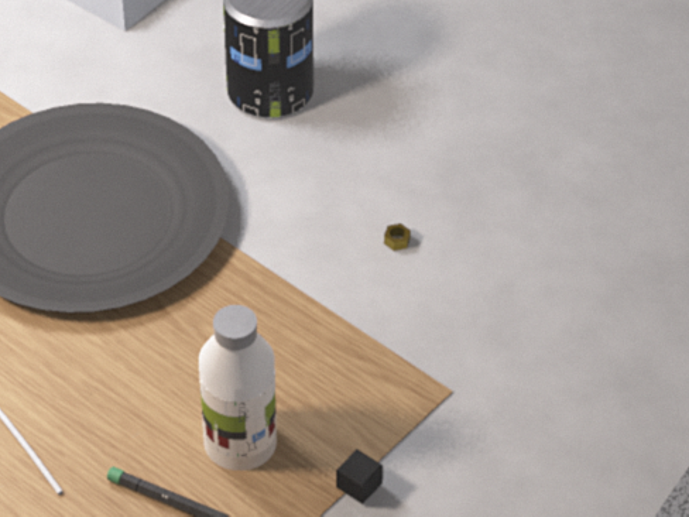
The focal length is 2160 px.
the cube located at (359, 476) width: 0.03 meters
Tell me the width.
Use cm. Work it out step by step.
Physical size = 3.0 cm (as stated)
So the width is 3.0 cm.
